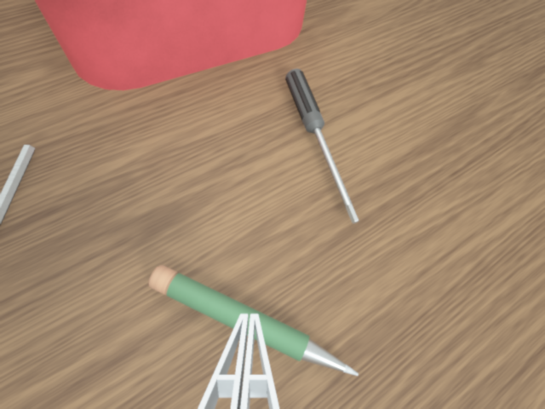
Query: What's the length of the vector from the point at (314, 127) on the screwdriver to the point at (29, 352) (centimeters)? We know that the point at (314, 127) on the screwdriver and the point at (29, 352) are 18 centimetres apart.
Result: 18 centimetres
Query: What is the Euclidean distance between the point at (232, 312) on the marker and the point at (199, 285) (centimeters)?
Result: Approximately 2 centimetres
